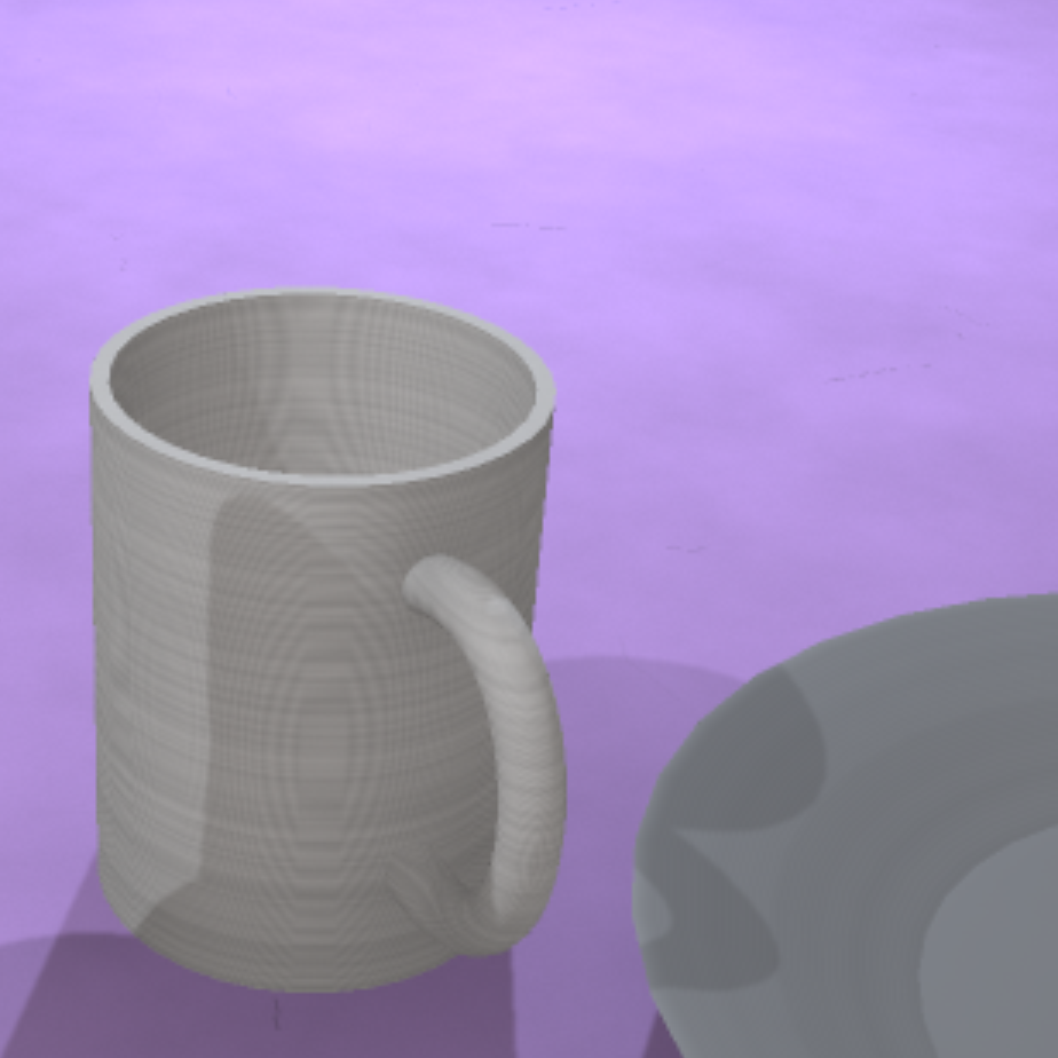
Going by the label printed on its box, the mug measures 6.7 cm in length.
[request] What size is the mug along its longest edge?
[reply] 6.7 cm.
